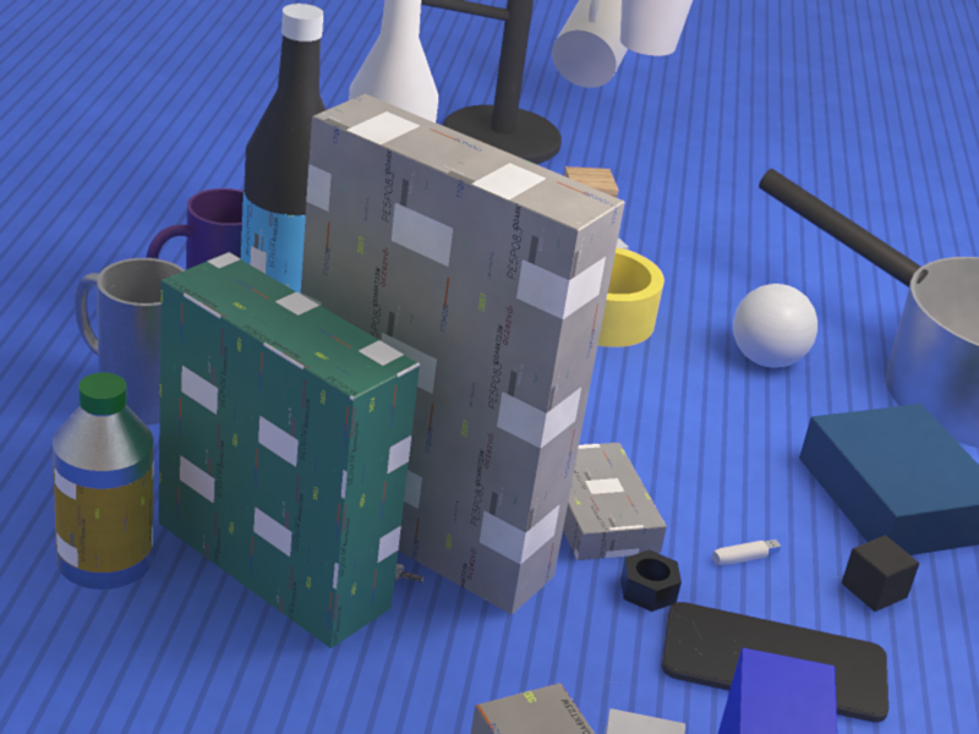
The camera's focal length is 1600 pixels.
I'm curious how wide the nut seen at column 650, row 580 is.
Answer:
About 41mm
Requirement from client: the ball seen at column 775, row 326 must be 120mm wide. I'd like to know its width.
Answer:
About 71mm
